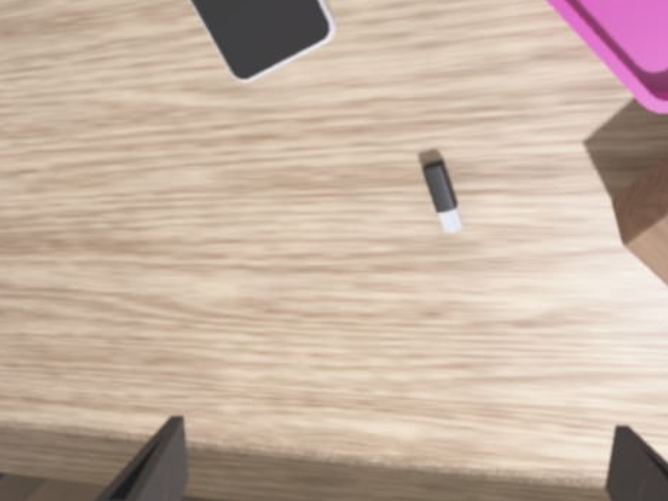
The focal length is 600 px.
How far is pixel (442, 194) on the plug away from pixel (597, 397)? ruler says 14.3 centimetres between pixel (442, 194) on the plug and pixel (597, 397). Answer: 14.3 centimetres.
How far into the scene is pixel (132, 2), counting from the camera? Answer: 28.2 centimetres.
